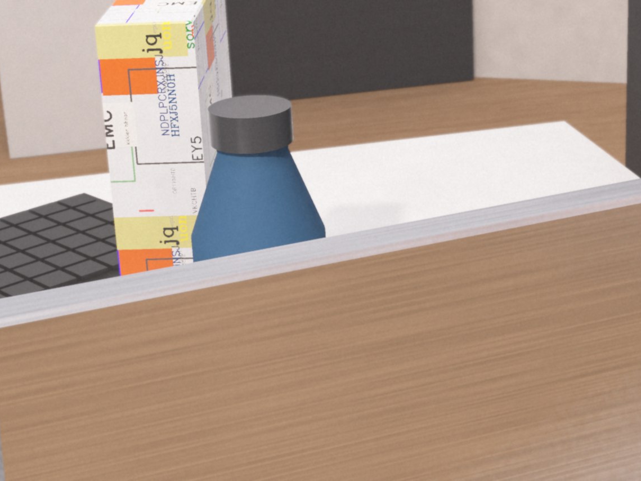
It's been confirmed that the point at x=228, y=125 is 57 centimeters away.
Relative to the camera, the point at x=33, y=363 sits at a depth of 25.6 centimeters.
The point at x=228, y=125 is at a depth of 57 centimeters.
